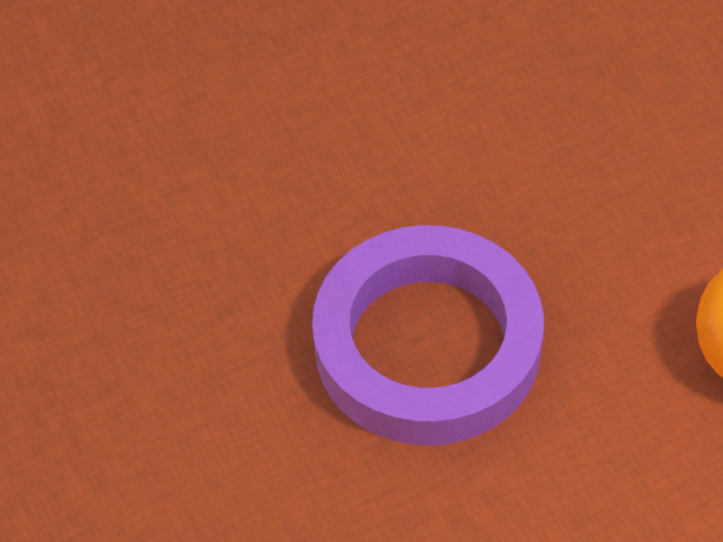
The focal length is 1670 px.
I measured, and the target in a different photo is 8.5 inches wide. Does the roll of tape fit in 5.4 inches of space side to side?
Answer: yes
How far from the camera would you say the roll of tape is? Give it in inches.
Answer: approx. 30.9 inches
